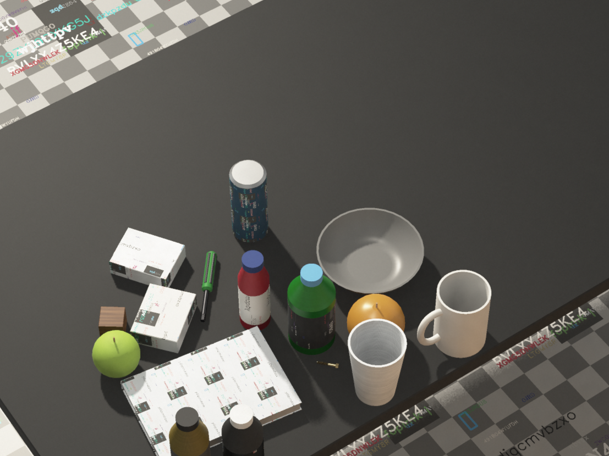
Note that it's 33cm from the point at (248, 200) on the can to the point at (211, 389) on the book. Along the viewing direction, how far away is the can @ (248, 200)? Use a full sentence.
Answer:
The can @ (248, 200) is at a depth of 319cm.
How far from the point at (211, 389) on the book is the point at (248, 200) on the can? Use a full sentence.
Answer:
The segment joining the point at (248, 200) on the can and the point at (211, 389) on the book has a length of 33cm.
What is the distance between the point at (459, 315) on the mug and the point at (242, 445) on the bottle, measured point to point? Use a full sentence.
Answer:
A string stretched from the point at (459, 315) on the mug to the point at (242, 445) on the bottle would measure 42cm.
